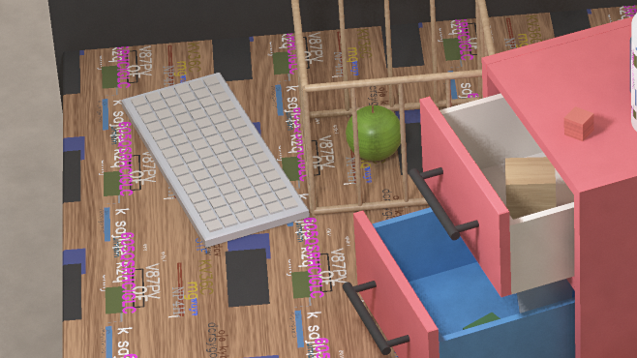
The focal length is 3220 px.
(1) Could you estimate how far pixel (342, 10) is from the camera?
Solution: 3.84 m
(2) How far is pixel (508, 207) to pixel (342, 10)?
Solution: 0.45 m
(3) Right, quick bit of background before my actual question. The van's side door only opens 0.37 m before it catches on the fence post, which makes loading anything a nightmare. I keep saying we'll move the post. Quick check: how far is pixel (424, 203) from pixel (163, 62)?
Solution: 0.45 m
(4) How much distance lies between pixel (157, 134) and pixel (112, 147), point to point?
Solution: 0.06 m
